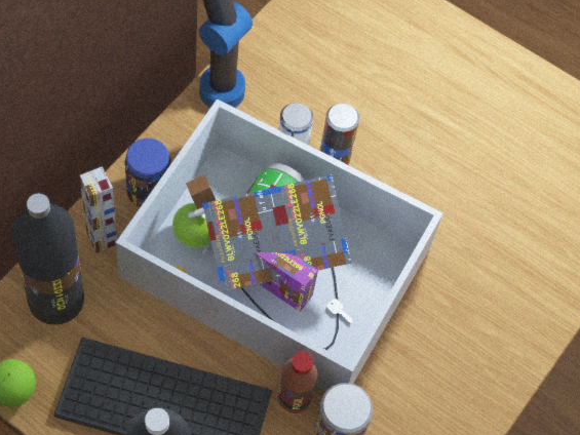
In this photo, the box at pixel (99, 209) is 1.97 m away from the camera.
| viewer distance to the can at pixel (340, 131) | 2.08 m |
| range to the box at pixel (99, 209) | 1.97 m |
